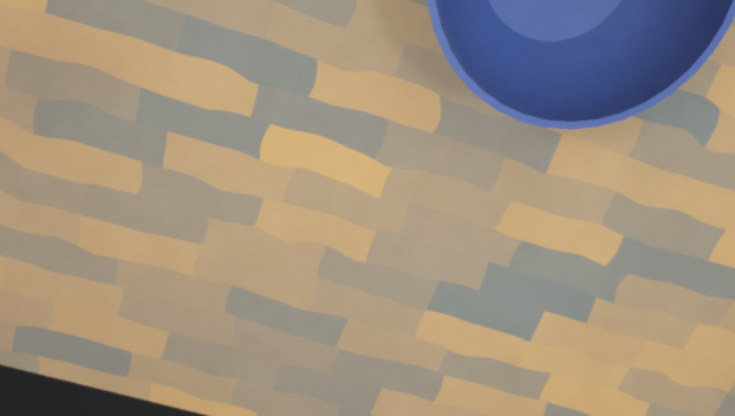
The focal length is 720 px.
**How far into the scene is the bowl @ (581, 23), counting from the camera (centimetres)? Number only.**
30.4

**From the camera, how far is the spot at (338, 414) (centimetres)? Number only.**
38.4

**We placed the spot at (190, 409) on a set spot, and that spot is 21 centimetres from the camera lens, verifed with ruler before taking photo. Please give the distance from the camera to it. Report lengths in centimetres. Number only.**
21

